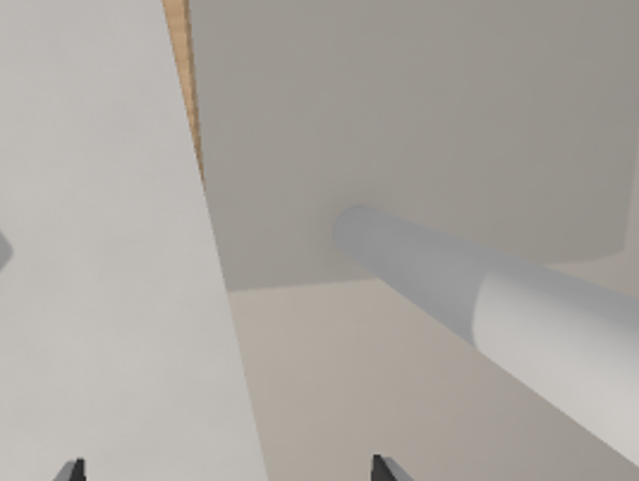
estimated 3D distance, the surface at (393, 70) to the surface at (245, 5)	26.1 cm
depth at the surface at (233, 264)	94.6 cm
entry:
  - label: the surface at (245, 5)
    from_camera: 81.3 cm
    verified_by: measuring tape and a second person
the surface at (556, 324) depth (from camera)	36.3 cm
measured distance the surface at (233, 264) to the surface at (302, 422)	31.7 cm
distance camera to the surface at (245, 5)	81.3 cm
